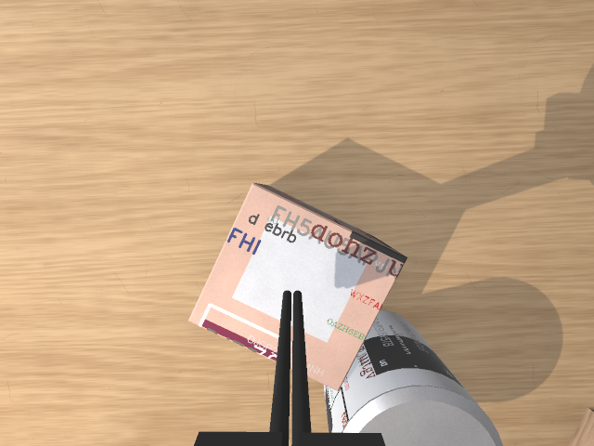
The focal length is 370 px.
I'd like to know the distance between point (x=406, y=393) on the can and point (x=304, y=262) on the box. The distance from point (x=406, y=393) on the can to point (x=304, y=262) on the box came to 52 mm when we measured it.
52 mm
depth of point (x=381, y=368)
About 130 mm
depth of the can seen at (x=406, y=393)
About 114 mm
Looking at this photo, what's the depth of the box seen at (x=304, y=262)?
About 128 mm
